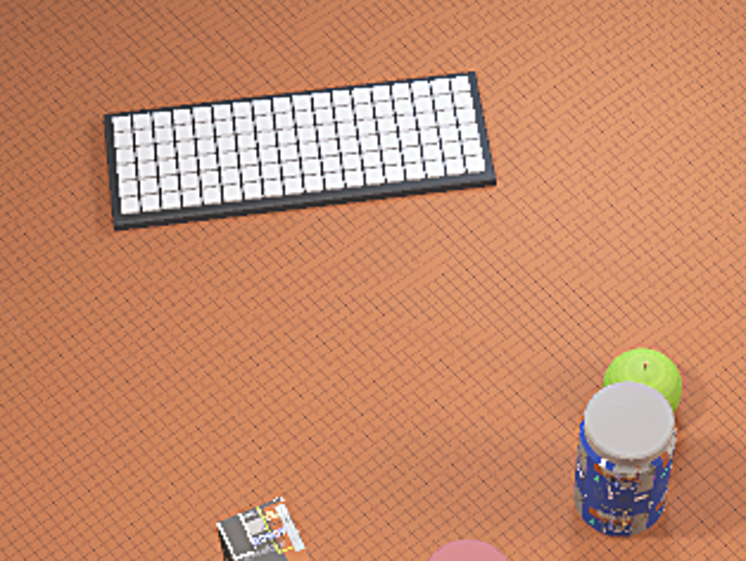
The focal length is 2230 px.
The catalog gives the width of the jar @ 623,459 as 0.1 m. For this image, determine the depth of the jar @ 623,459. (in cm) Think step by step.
Real size = 10.0 cm, as given
Opposite edges: (578, 453), (670, 466)
Apparent size = sqrt((670 - 578)**2 + (466 - 453)**2) = 93 px
Distance from the camera = focal length * real size / apparent size = 2230 * 10.0 / 93 = 239.8 cm
